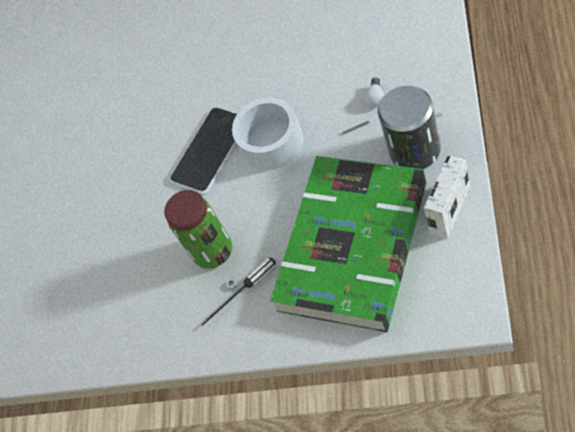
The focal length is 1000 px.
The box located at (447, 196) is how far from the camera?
Looks like 129.4 centimetres.
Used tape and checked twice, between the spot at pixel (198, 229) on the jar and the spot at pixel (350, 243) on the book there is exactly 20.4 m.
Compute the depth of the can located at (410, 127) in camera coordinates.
Roughly 131.4 centimetres.
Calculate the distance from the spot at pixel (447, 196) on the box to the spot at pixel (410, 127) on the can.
~10.4 centimetres
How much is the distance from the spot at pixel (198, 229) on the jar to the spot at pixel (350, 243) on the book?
About 20.4 centimetres, going by the photo. Is 20.4 m a typo?
